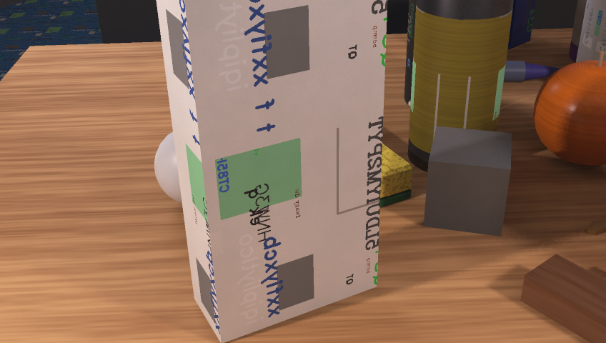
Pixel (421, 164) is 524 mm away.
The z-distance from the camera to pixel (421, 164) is 524 mm.
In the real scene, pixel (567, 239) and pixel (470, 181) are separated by 73 mm, point to point.
